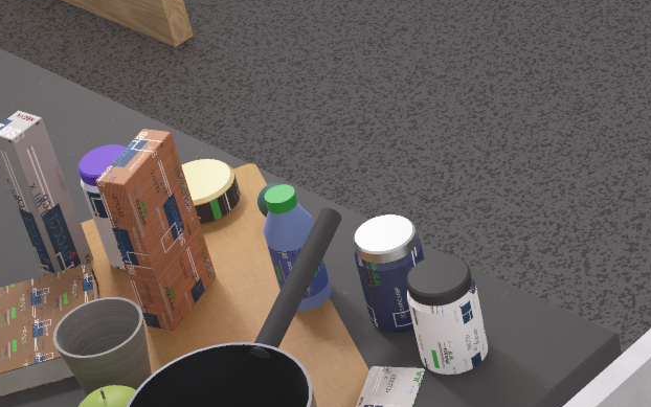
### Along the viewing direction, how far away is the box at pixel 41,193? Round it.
It's about 6 feet away.

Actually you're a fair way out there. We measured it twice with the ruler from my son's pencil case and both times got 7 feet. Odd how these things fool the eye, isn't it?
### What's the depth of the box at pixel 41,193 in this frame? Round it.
It's 7 feet, as stated.

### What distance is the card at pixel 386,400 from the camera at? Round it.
6 feet.

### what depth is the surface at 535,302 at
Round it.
Depth: 6 feet.

